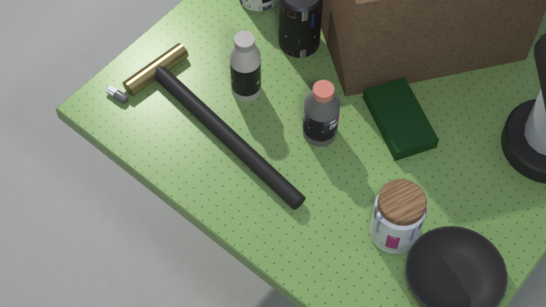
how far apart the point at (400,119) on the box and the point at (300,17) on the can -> 0.7 feet
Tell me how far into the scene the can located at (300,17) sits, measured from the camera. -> 4.4 feet
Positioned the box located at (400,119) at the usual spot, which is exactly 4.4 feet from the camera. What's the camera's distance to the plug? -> 4.5 feet
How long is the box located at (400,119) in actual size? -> 0.4 feet
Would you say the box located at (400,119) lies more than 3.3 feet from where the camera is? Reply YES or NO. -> YES
